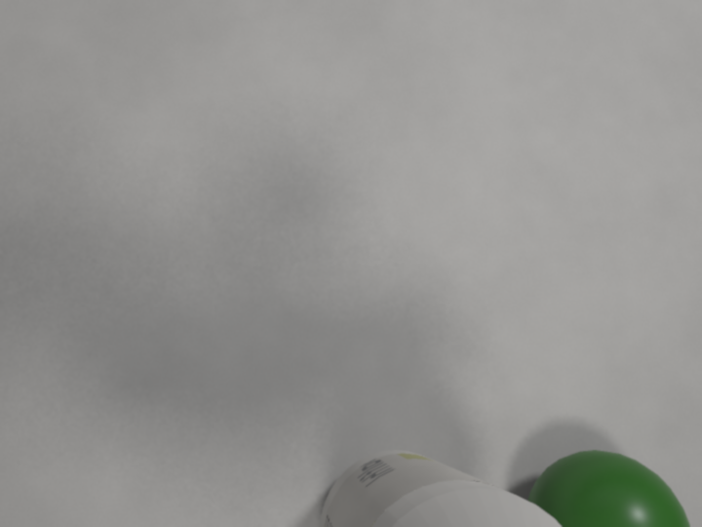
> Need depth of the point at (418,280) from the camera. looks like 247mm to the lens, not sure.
Roughly 259mm
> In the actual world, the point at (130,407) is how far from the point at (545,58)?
Roughly 251mm
